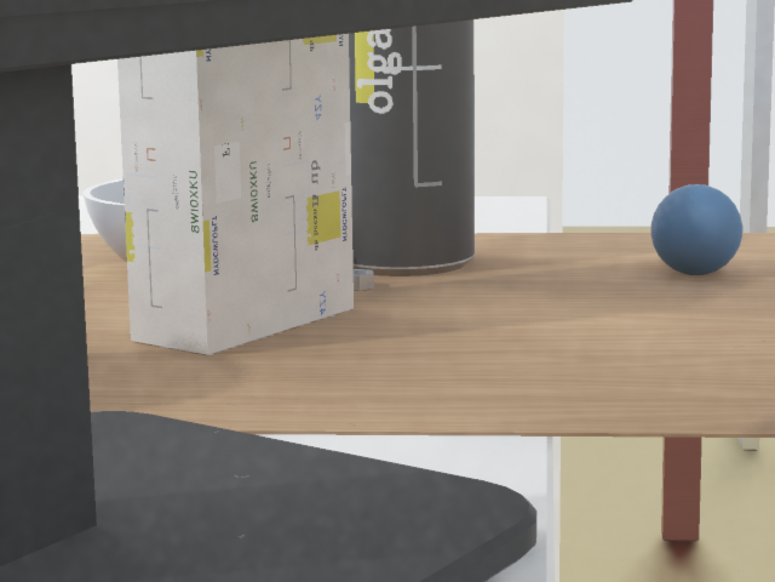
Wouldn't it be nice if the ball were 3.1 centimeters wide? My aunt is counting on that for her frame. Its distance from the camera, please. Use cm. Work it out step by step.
Real size ≈ 3.8 cm
Edges: (652, 229), (741, 229)
Apparent size = 741 - 652 = 89 px
Focal length ≈ 1690 px
Distance from the camera = focal length * real size / apparent size = 1690 * 3.8 / 89 = 72.2 cm
